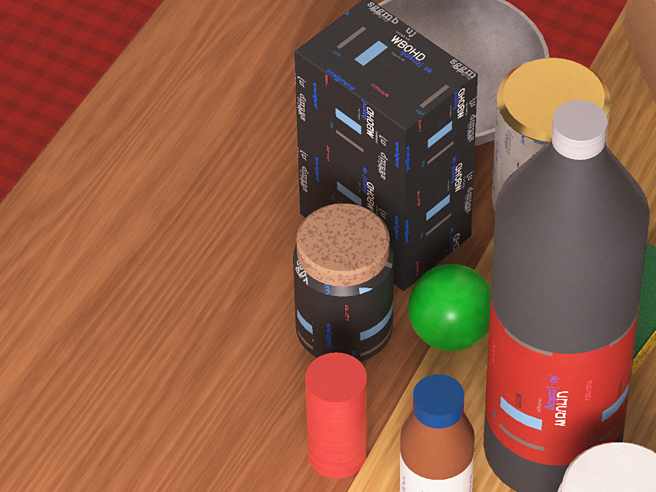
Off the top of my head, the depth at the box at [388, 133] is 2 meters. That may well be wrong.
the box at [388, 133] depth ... 1.7 meters
